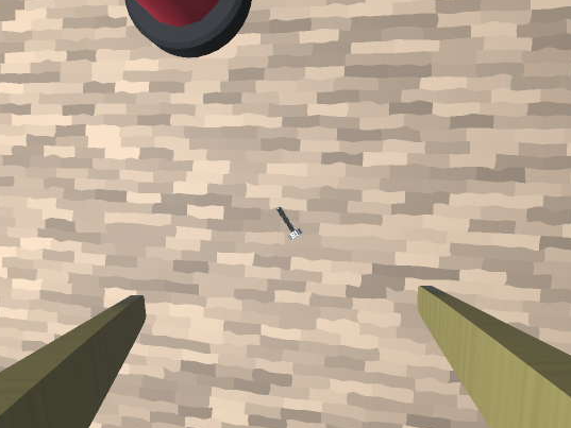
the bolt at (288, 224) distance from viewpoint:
26.8 cm.
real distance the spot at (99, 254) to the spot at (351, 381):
21 cm.
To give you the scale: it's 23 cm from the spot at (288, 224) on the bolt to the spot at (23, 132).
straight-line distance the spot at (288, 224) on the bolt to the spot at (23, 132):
23 cm.
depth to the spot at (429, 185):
26 cm.
